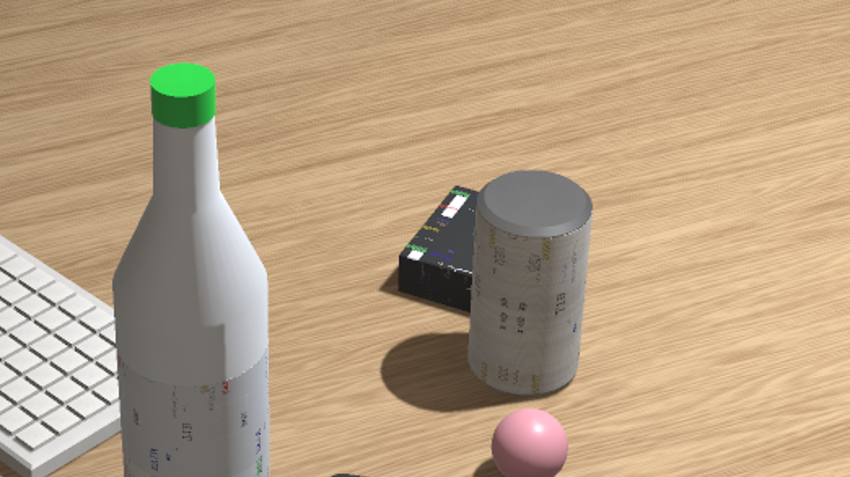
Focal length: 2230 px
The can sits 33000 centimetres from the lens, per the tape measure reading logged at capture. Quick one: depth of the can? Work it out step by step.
33000 centimetres can't be right, so I'll go by the picture.
Actual span ≈ 6.4 cm
Edges: (473, 279), (585, 285)
Apparent span = √((585 - 473)² + (285 - 279)²) = 112 px
Distance from the camera = focal length × actual span / apparent span = 2230 × 6.4 / 112 = 127.4 cm
